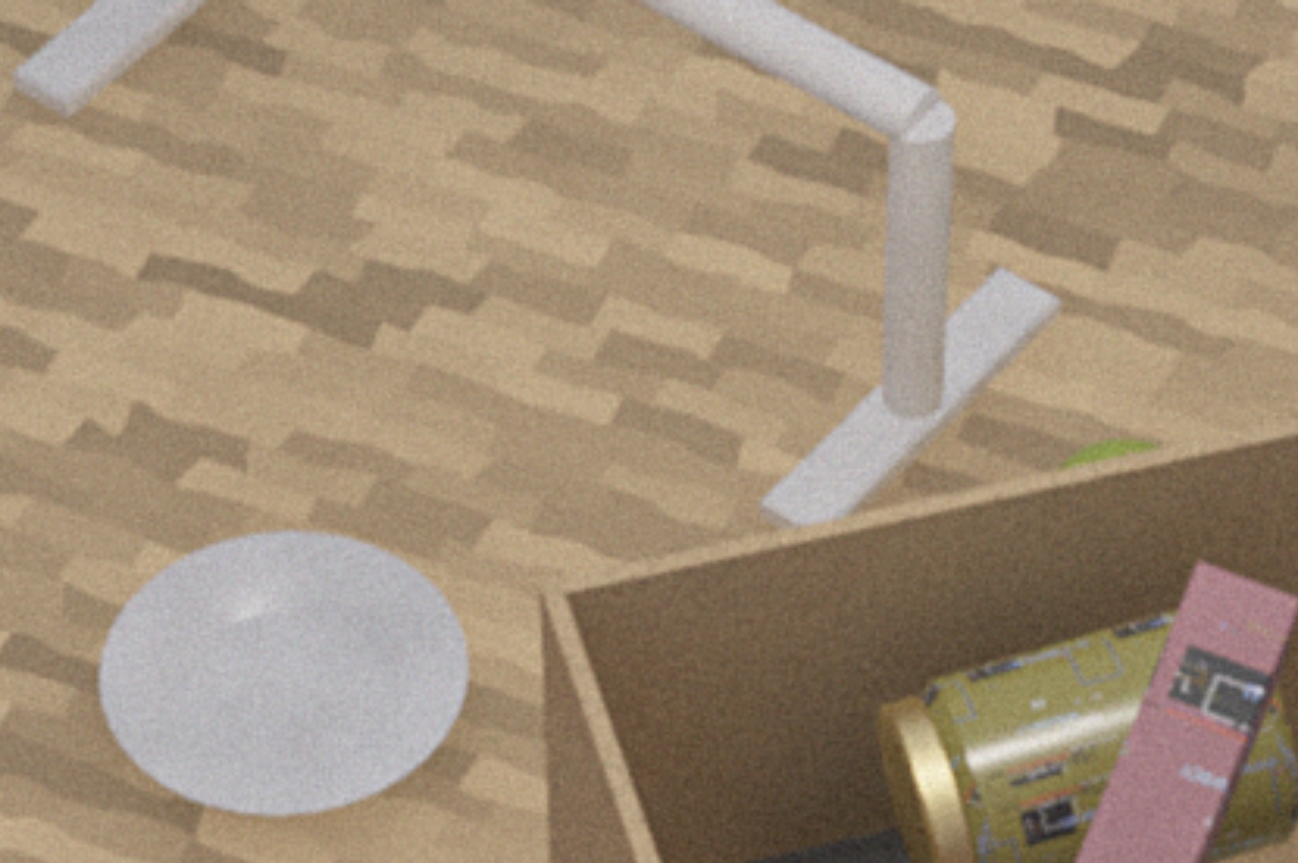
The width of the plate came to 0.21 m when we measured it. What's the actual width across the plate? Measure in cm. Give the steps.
Actual span = 21.0 cm (given)
Answer: 21.0 cm
